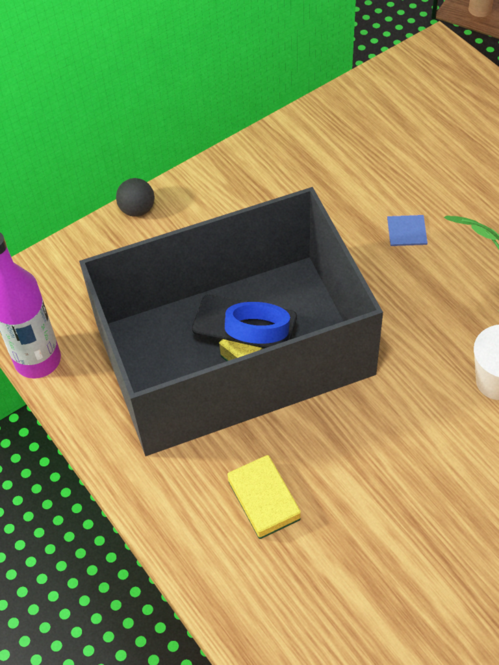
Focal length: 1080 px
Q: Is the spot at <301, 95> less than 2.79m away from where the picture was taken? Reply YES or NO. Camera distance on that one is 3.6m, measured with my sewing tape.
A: NO
